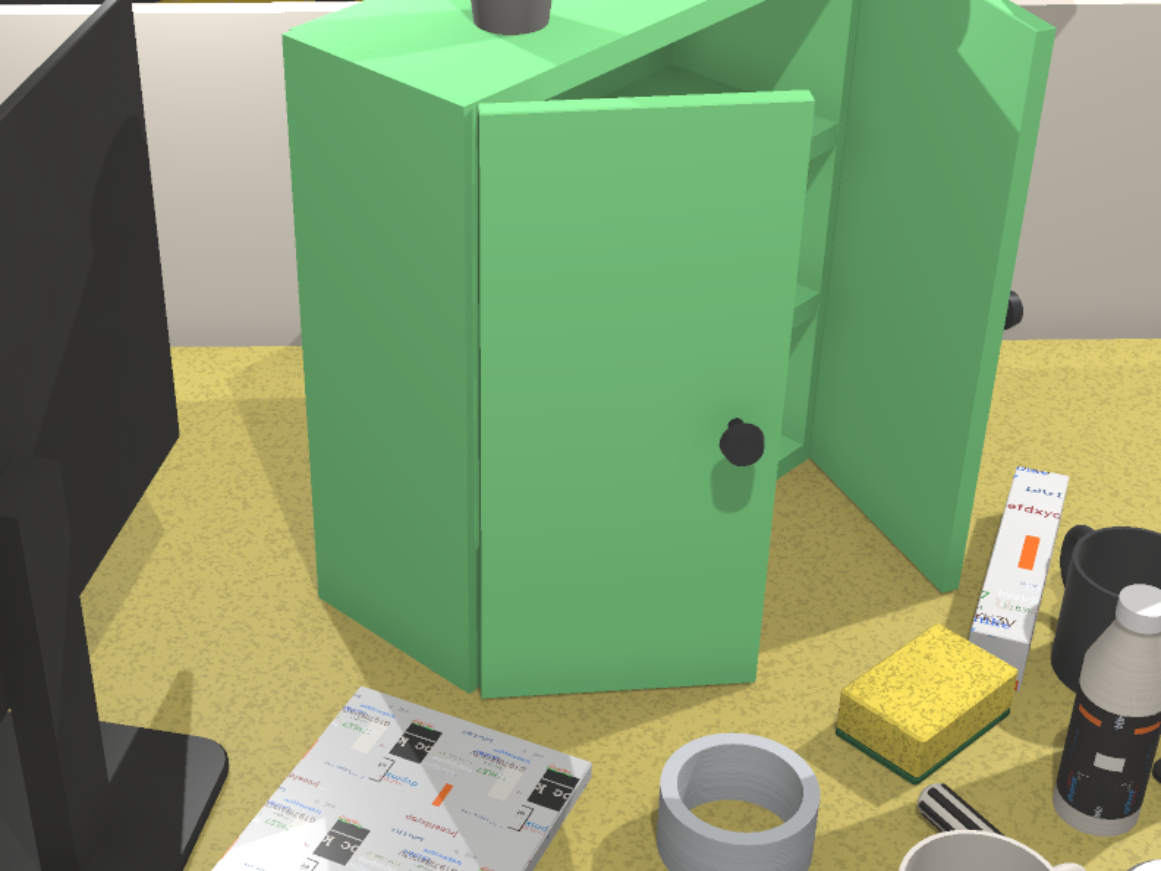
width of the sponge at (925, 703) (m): 0.07
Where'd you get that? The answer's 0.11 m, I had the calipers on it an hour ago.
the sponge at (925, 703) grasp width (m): 0.11
